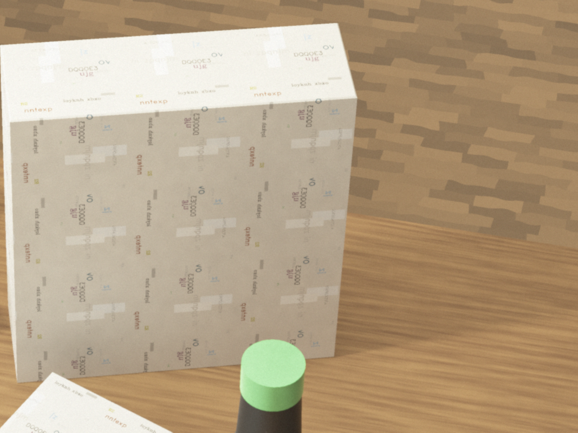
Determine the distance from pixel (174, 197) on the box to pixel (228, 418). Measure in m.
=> 0.15 m
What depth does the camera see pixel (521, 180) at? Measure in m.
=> 3.04 m
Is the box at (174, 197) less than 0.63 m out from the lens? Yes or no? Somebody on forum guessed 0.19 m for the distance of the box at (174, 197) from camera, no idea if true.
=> no
